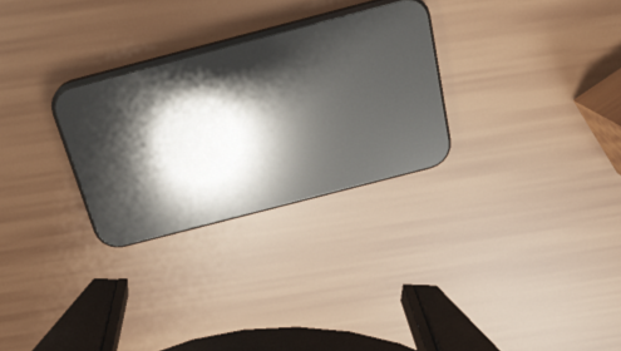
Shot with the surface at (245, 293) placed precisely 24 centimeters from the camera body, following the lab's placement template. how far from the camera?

24 centimeters

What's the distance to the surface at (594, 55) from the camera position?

23 centimeters

